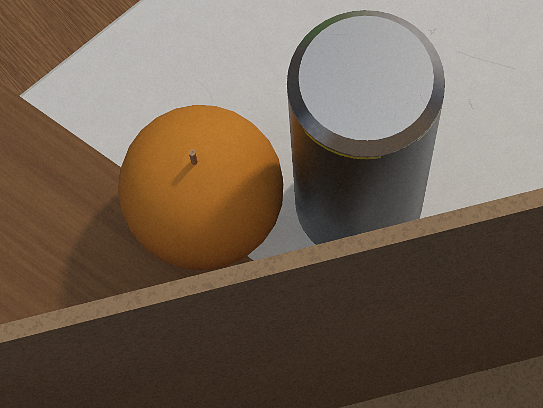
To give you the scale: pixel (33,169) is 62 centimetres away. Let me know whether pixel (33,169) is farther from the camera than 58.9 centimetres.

Yes

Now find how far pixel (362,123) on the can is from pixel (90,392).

The distance from pixel (362,123) on the can to pixel (90,392) is 12.4 centimetres.

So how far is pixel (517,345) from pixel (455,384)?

Straight-line distance, pixel (517,345) to pixel (455,384): 4.2 centimetres.

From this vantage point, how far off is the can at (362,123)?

Seen from the camera, the can at (362,123) lies at a depth of 47.8 centimetres.

